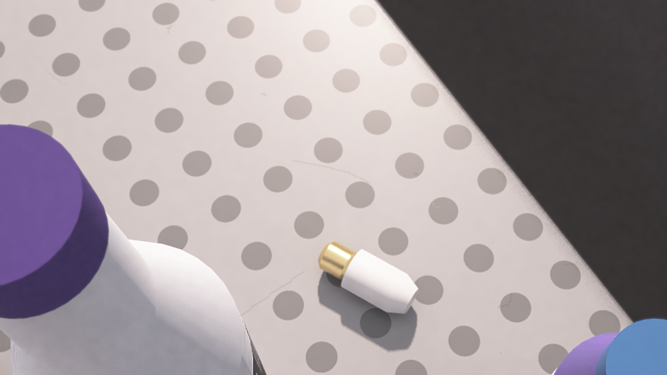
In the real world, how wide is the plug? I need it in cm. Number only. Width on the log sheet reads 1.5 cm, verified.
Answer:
1.5
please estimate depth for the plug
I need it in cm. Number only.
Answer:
31.9
